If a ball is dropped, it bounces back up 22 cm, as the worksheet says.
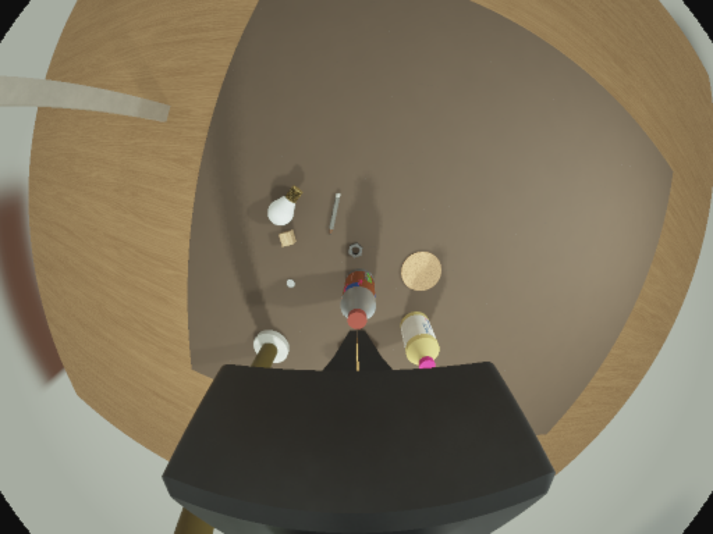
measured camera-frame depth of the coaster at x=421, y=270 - 54 cm
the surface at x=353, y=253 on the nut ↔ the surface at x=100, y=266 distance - 257 cm
